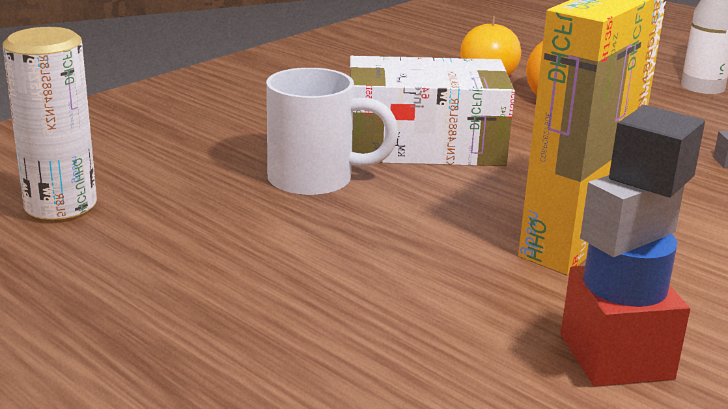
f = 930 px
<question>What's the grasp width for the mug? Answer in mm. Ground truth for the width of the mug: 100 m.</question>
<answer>Roughly 101 mm. The 100 m figure must have the wrong number or unit.</answer>
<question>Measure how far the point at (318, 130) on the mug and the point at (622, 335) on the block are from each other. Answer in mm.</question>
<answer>Approximately 285 mm.</answer>
